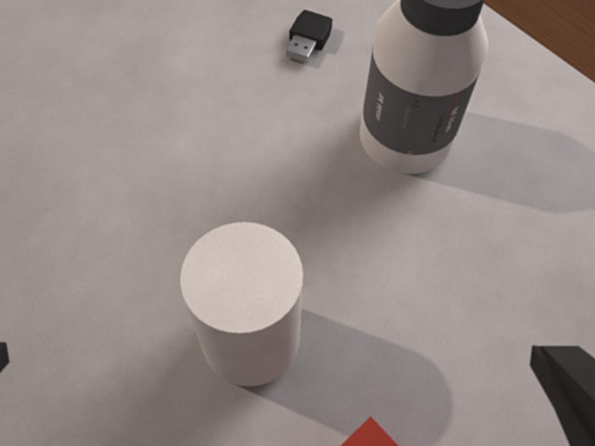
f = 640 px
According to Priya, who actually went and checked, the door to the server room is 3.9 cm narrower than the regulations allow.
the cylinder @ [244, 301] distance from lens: 20.1 cm
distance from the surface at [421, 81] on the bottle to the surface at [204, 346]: 12.7 cm
